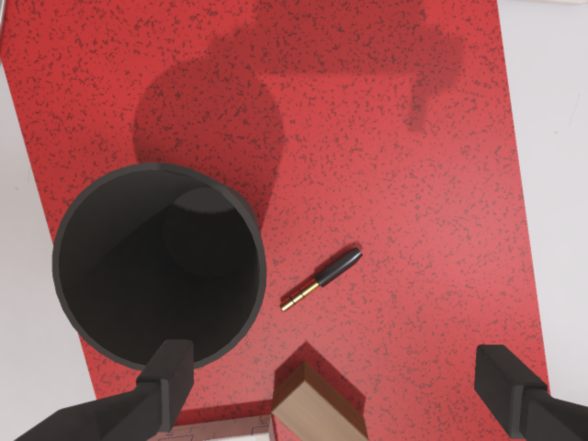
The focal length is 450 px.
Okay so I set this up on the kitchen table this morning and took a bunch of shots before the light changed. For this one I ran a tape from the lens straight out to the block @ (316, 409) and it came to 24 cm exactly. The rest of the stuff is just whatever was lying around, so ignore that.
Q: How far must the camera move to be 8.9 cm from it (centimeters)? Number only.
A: 15.1
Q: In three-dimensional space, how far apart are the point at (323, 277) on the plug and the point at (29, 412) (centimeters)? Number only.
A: 19.7
